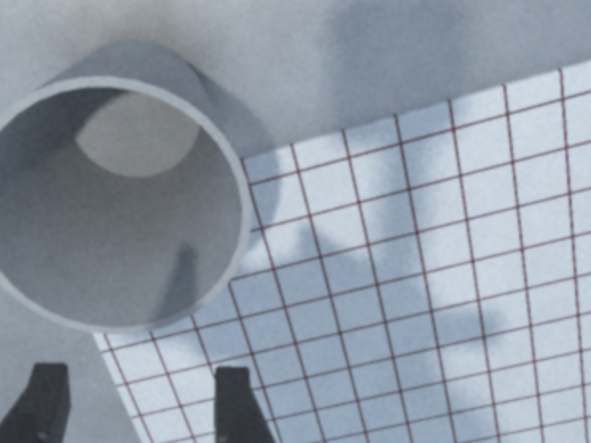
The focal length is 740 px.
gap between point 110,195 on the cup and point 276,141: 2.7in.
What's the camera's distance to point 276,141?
11.6in
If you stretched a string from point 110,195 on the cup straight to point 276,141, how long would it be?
2.7in
